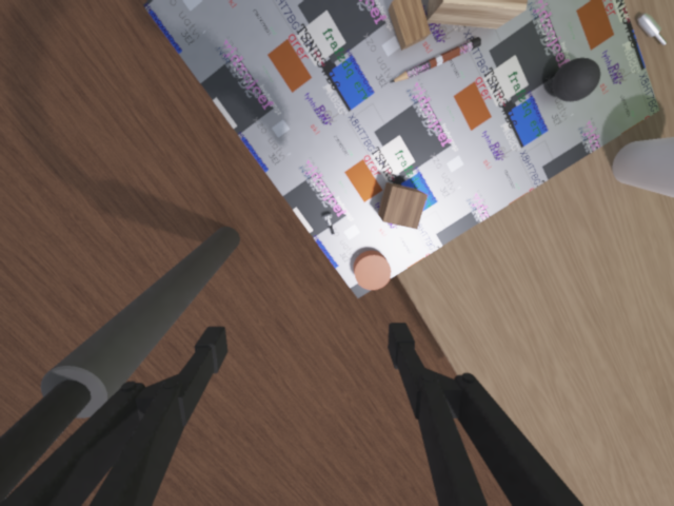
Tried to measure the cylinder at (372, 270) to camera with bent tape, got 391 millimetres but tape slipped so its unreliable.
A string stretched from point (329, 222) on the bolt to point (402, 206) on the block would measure 94 millimetres.
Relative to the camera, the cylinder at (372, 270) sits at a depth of 430 millimetres.
